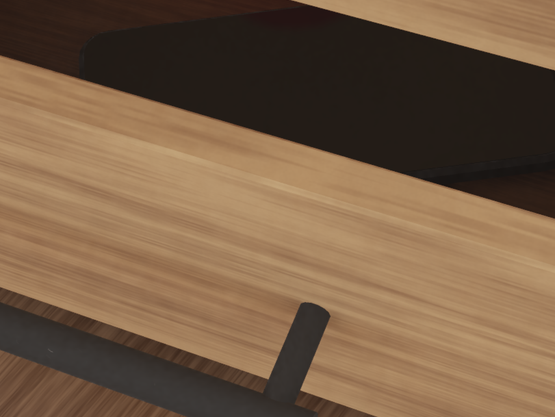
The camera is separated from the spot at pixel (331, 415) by 14.8 inches.
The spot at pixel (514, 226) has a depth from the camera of 10.2 inches.
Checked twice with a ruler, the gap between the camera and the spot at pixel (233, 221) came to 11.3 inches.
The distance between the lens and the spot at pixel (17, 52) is 16.7 inches.
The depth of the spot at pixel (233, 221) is 11.3 inches.
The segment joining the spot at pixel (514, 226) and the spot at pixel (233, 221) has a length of 2.5 inches.
